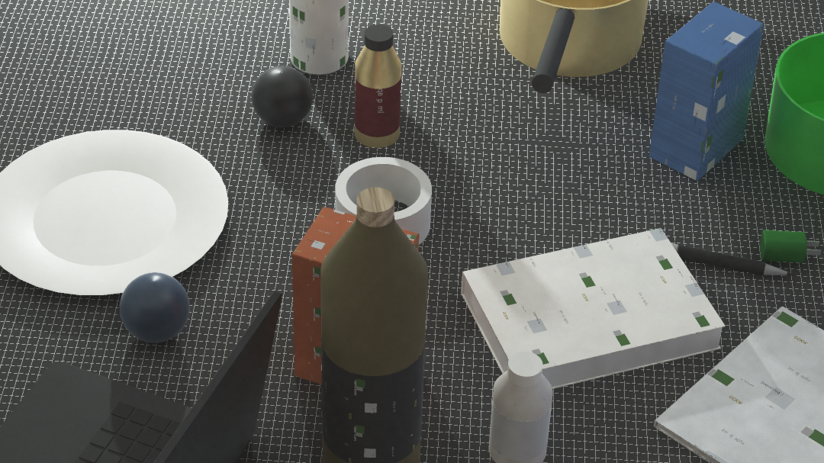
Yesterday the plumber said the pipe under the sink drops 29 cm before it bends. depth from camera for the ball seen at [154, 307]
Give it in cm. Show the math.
Physical span: about 6.5 cm
Opposite edges: (120, 307), (189, 307)
Span in pixels = 189 - 120 = 69 px
Focal length: about 1870 px
Depth = focal length * physical span / span in pixels = 1870 * 6.5 / 69 = 176.2 cm
